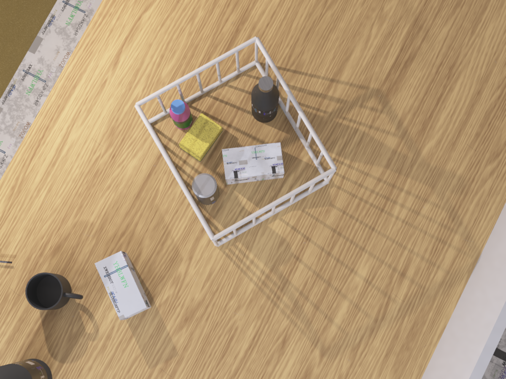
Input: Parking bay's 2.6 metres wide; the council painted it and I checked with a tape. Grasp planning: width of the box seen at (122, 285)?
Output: Width-wise, the box seen at (122, 285) comes in at 0.07 metres.
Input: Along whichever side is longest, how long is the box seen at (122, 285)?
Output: Along its longest axis, the box seen at (122, 285) measures 0.14 metres.
